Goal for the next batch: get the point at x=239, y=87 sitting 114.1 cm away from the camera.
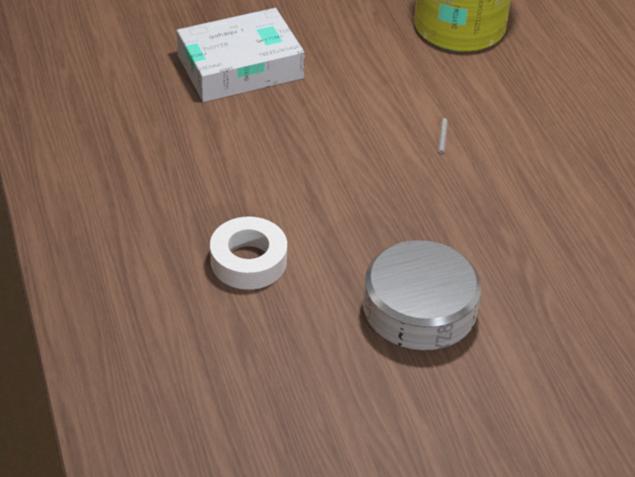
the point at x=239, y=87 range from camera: 114.4 cm
